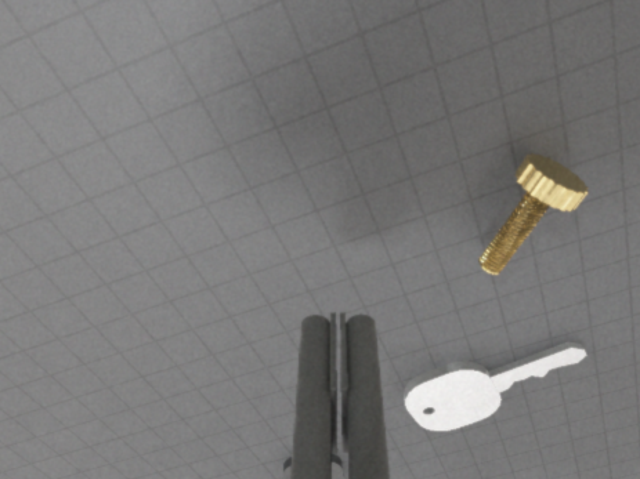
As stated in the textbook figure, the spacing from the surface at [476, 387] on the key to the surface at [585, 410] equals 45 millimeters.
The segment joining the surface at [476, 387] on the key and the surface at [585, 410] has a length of 45 millimeters.
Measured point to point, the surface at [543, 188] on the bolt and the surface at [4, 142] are 110 millimeters apart.
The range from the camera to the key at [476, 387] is 164 millimeters.
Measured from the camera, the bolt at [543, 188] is 111 millimeters away.
